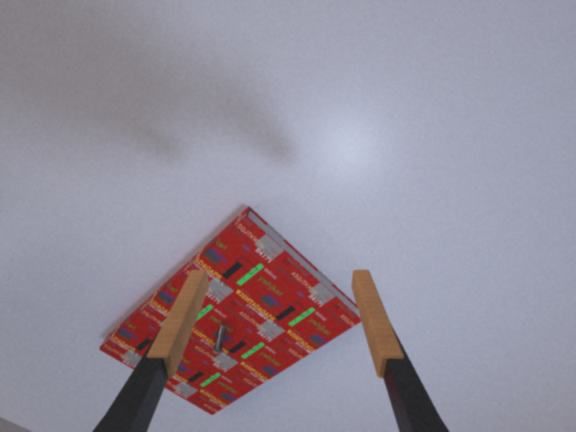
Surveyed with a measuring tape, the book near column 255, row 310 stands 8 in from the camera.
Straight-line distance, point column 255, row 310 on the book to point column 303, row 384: 4.3 in.
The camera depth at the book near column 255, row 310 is 8 in.
